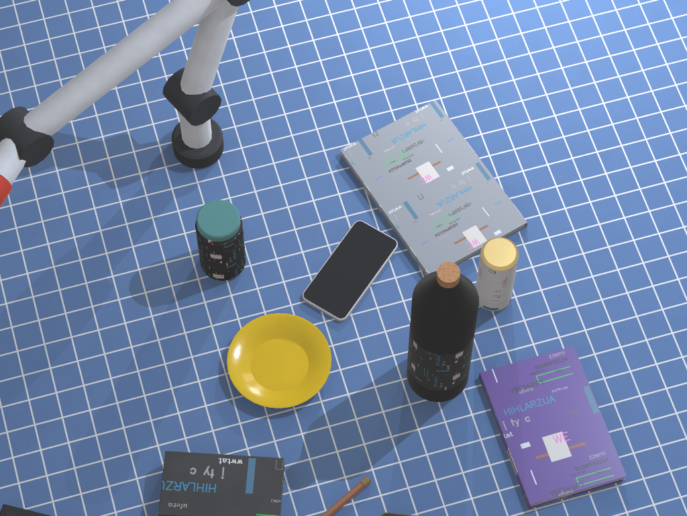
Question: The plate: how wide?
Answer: Around 0.15 metres.

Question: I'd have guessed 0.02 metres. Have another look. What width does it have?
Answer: Around 0.15 metres.

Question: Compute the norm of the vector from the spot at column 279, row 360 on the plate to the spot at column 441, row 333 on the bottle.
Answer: Around 0.31 metres.

